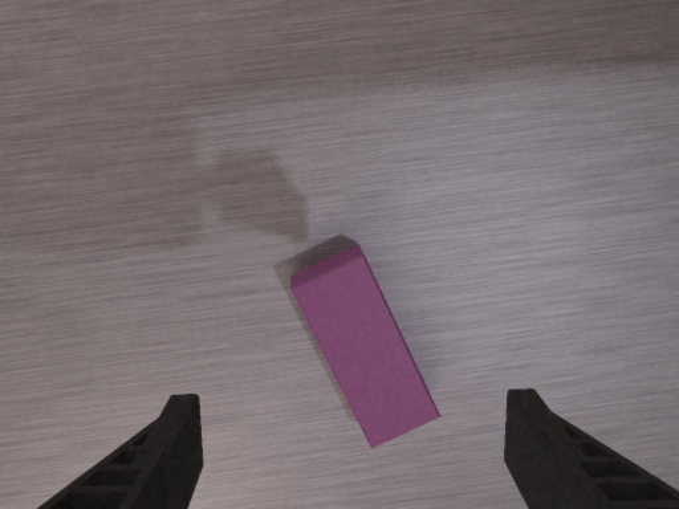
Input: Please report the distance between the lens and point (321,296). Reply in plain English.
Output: I'd say 25.6cm.
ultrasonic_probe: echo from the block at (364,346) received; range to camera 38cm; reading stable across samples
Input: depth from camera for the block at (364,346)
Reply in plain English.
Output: From what you told me, 38cm.
